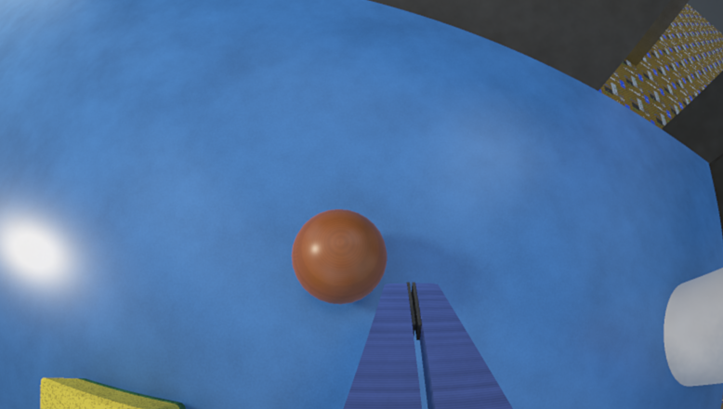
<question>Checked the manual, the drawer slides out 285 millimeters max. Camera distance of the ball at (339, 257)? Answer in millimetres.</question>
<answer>Approximately 125 millimeters</answer>
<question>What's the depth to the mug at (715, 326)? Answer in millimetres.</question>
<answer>Approximately 119 millimeters</answer>
